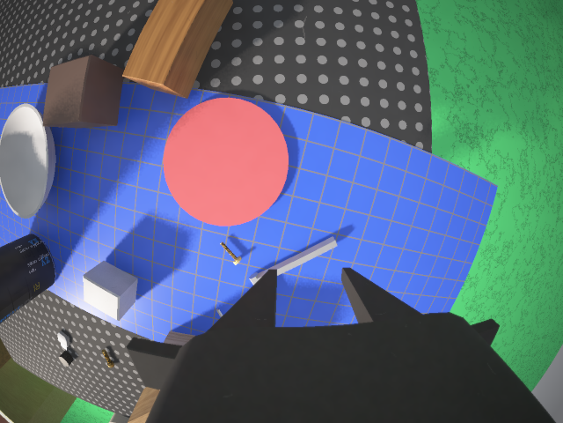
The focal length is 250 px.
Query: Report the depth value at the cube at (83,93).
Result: 113 mm.
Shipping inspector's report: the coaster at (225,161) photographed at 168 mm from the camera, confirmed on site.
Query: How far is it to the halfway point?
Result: 84 mm.
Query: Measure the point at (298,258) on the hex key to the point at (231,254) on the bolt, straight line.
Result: 50 mm.
